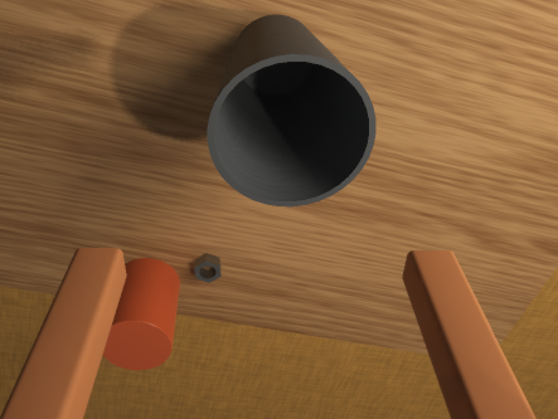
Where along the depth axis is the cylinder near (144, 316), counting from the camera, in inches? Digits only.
13.9
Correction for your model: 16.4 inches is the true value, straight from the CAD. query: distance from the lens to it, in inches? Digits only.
16.4
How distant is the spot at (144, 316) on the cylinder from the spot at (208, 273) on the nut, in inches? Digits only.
3.2
